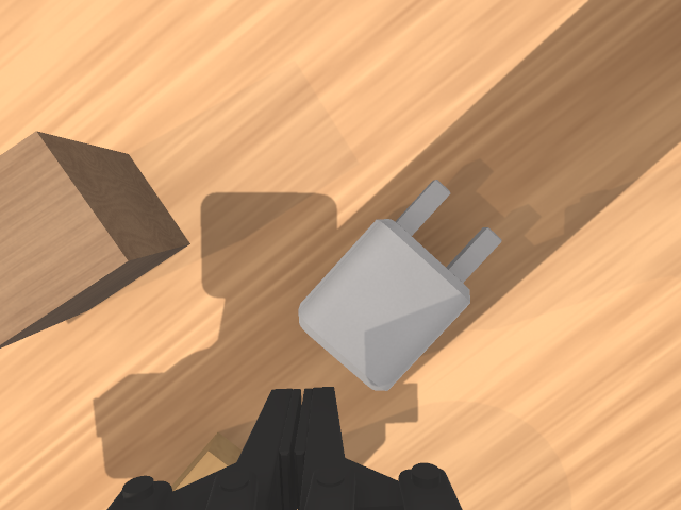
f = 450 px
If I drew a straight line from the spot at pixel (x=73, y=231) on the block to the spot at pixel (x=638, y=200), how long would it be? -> 17 centimetres
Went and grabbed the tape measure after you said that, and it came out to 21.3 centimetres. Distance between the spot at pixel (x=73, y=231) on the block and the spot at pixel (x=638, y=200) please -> 21.3 centimetres
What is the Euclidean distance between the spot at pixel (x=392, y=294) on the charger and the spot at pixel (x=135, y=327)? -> 11.2 centimetres
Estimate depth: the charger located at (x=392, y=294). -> 16.5 centimetres
